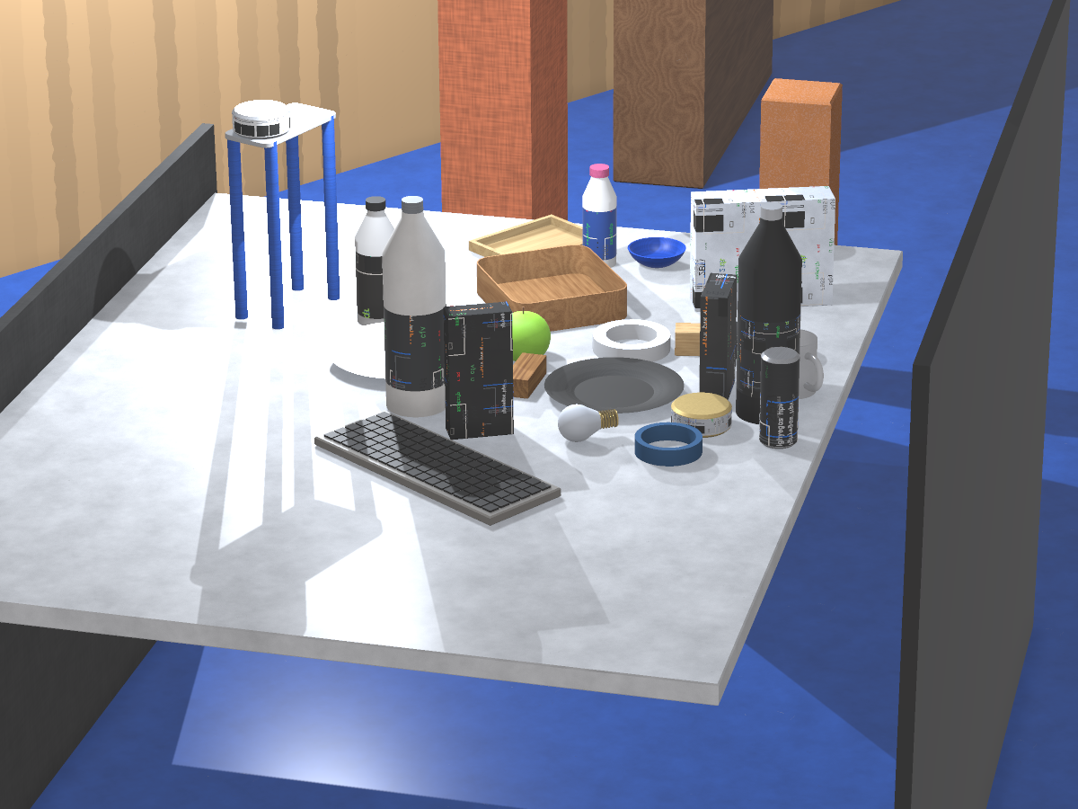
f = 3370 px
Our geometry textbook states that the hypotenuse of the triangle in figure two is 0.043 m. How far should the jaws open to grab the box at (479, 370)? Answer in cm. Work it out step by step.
Depth ≈ 465.0 cm
Edge pixels: (445, 371), (512, 370)
Size in pixels = √((512 - 445)² + (371 - 370)²) = 67 px
Actual size = depth × size in pixels / focal length = 465.0 × 67 / 3370 = 9.2 cm
